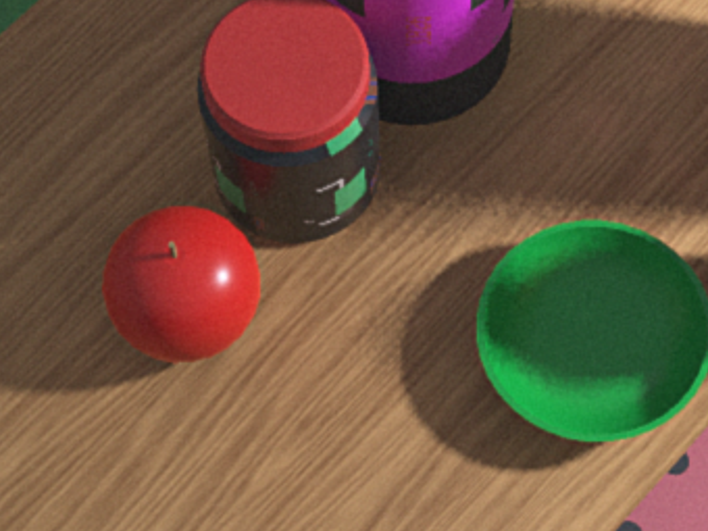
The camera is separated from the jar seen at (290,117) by 85 cm.
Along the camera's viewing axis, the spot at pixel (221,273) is 88 cm out.
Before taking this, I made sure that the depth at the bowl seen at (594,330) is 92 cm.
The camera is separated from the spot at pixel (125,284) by 88 cm.
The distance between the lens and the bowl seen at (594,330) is 92 cm.
